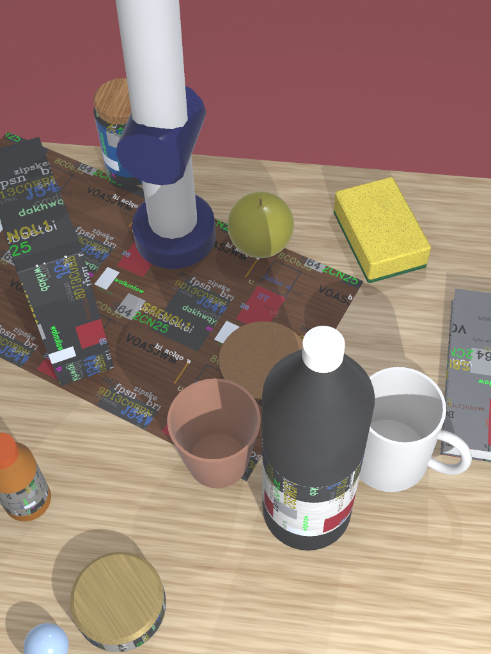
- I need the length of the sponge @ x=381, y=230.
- approx. 11.8 cm
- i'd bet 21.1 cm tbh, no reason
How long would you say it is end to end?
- approx. 11.8 cm
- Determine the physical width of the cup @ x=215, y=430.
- approx. 8.6 cm
